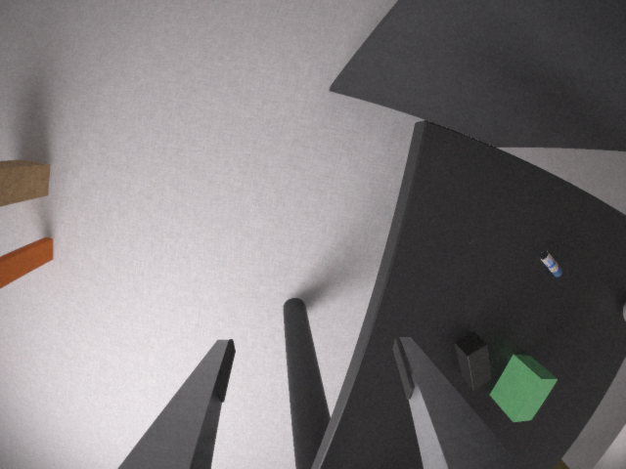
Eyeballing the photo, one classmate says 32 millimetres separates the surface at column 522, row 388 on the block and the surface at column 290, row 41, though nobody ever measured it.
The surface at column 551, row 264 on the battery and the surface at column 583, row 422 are 587 millimetres apart.
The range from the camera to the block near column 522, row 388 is 344 millimetres.
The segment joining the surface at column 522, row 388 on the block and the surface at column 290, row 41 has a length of 1179 millimetres.
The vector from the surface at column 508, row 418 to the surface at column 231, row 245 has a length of 1007 millimetres.
